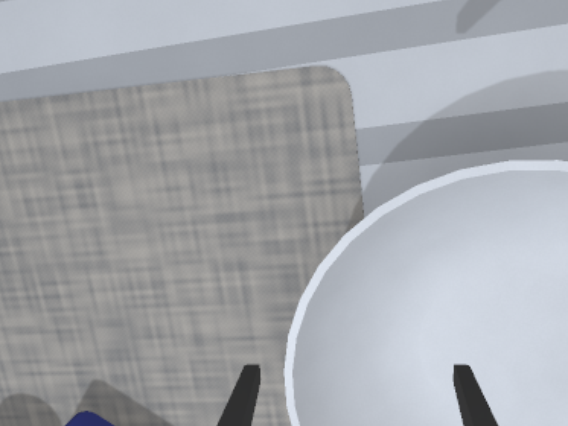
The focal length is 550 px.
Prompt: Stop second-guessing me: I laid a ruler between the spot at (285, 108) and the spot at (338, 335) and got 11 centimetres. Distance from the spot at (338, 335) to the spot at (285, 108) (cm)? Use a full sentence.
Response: As the crow flies, the spot at (285, 108) to the spot at (338, 335) is 11 cm.

